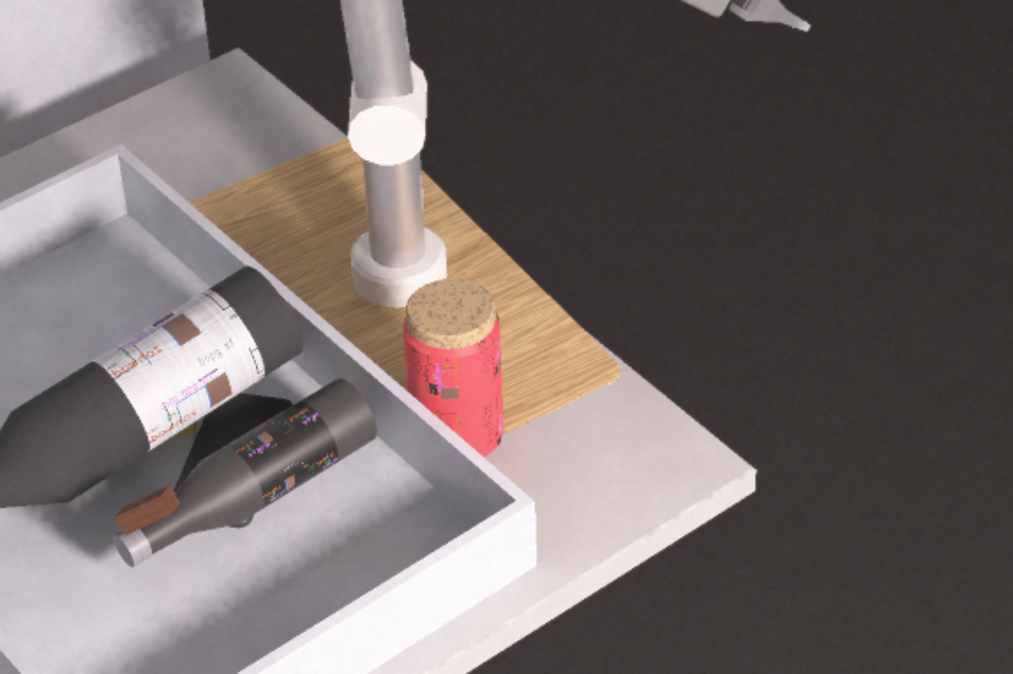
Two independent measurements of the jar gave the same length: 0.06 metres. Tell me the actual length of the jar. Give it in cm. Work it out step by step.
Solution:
Actual size ≈ 6.0 cm (your figure)
No estimate is needed, so the answer is 6.0 cm.
